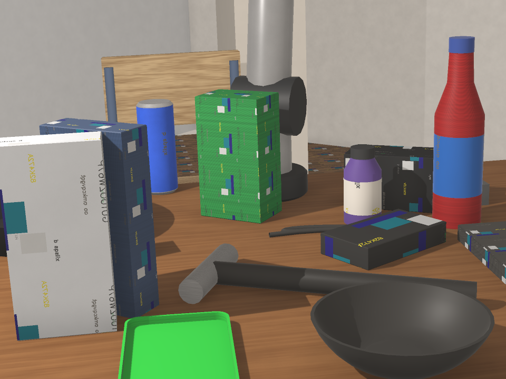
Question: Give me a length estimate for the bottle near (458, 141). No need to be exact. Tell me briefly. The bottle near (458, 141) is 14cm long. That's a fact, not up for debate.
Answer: No need to estimate: it's 14cm.

